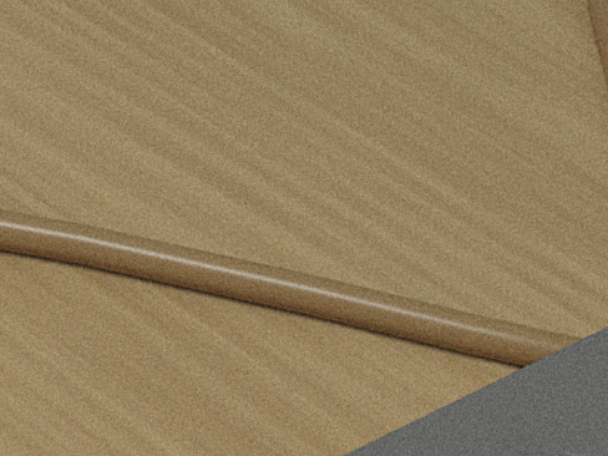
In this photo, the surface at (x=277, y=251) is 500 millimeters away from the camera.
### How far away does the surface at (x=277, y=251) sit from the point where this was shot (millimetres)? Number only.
500

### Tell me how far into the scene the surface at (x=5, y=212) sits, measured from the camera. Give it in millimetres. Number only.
491

